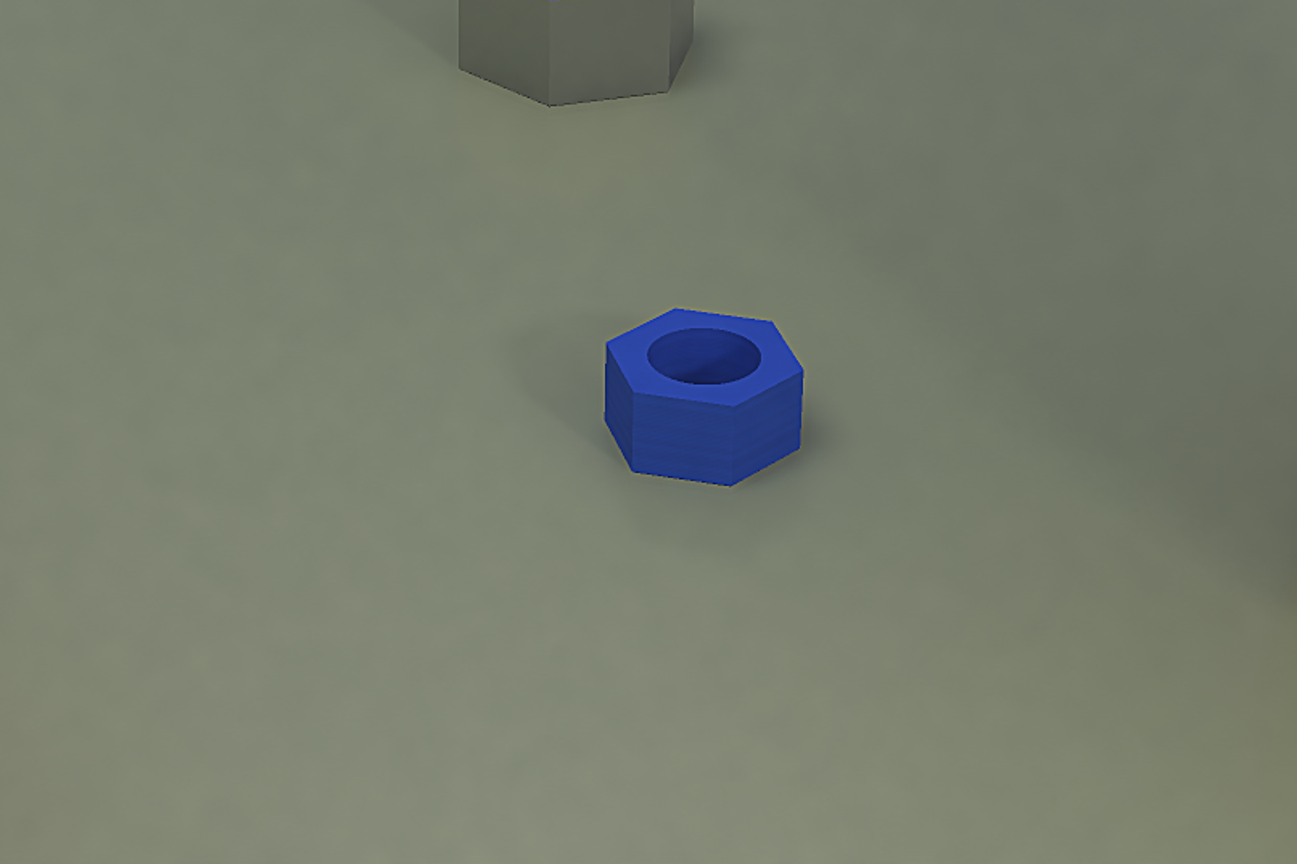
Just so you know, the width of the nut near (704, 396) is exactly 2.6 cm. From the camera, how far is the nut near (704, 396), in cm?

44 centimeters from the camera.

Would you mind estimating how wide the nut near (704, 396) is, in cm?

2.6 centimeters

